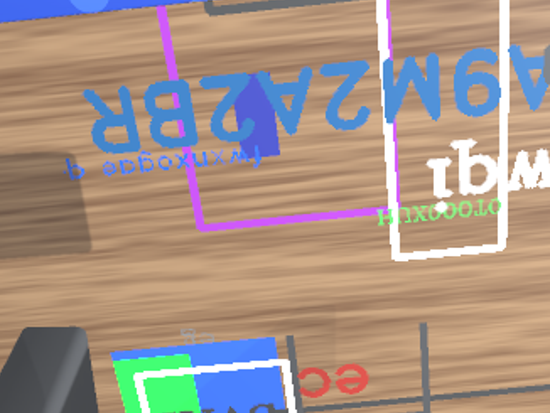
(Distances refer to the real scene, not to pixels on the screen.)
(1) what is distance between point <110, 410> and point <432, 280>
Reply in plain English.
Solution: Around 8.1cm.
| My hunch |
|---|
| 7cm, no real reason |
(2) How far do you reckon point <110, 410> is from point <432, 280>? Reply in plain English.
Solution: I get 8.1cm.
